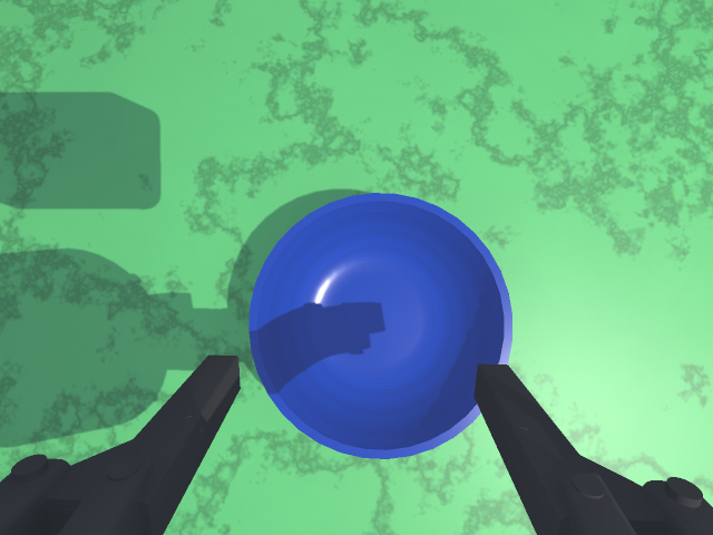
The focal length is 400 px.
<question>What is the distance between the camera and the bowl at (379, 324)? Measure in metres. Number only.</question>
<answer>0.163</answer>
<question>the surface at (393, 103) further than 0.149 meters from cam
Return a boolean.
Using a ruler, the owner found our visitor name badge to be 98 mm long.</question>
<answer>true</answer>
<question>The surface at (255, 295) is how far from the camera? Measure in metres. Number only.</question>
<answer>0.143</answer>
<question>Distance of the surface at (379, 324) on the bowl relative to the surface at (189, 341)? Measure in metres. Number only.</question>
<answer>0.079</answer>
